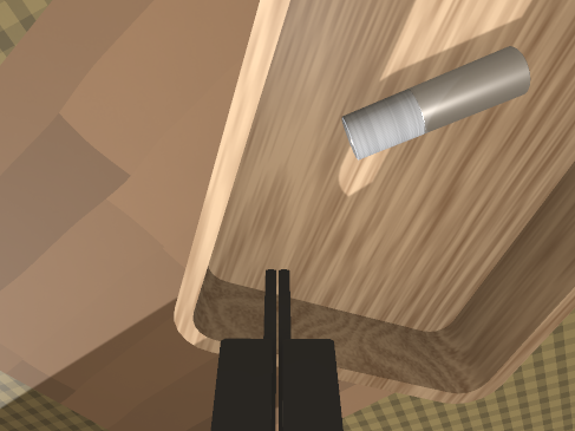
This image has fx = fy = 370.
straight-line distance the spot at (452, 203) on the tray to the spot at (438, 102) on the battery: 1.8 inches
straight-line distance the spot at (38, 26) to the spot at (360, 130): 3.9 inches
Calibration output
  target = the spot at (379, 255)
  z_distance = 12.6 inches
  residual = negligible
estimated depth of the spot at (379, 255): 12.6 inches
